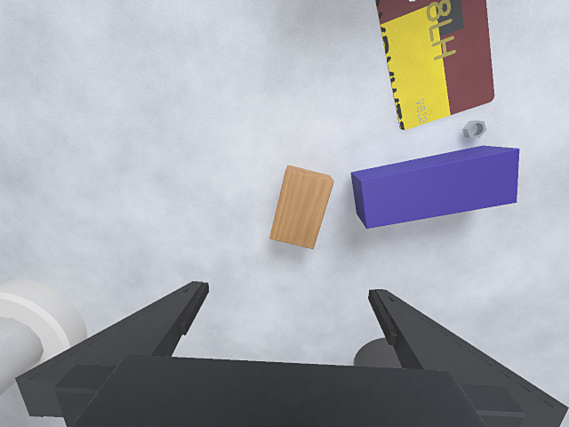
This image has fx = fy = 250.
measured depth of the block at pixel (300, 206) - 15.2 centimetres
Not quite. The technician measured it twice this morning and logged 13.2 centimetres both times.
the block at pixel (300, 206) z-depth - 13.2 centimetres
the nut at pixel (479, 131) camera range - 13.2 centimetres
